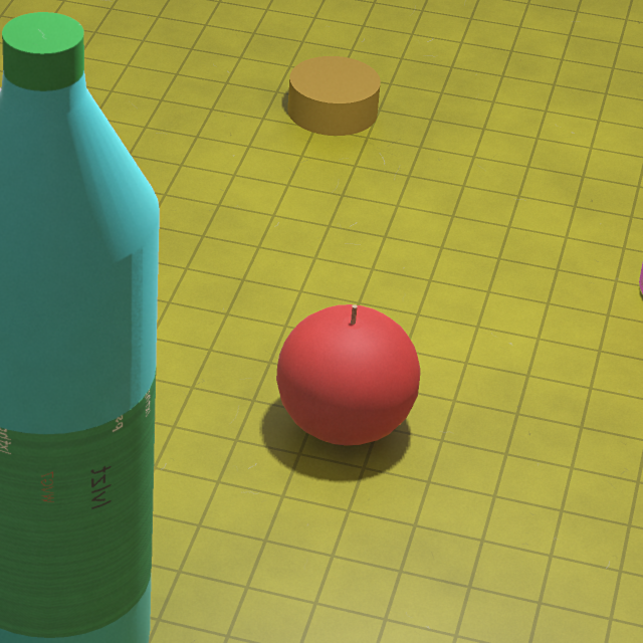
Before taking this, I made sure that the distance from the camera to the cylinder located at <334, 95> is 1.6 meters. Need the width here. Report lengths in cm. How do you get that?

Distance from the camera ≈ 160.0 cm (given)
Edge pixels: (288, 92), (377, 98)
Apparent size = sqrt((377 - 288)^2 + (98 - 92)^2) = 89 px
Focal length ≈ 2130 px
True size = distance from the camera * apparent size / focal length = 160.0 * 89 / 2130 = 6.7 cm
